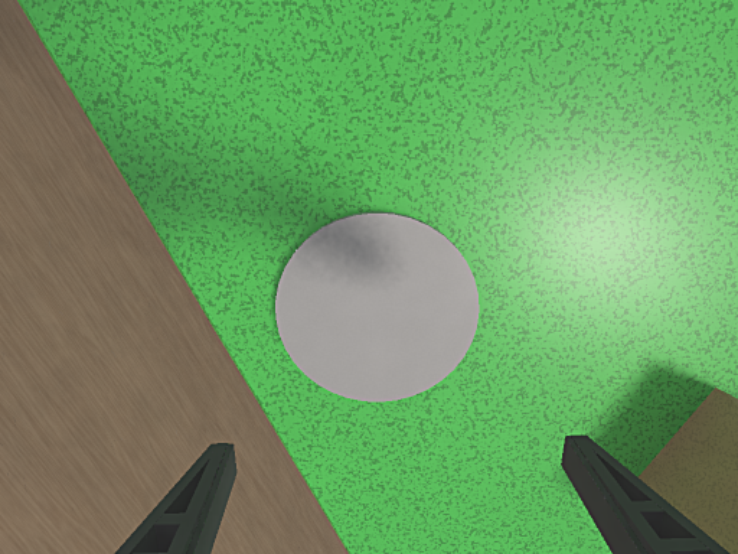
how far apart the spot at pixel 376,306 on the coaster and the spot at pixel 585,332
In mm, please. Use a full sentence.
In the real scene, the spot at pixel 376,306 on the coaster and the spot at pixel 585,332 are separated by 94 mm, point to point.
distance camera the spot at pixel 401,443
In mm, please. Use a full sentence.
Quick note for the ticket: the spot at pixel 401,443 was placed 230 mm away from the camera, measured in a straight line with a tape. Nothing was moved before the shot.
The depth at the spot at pixel 401,443 is 230 mm.
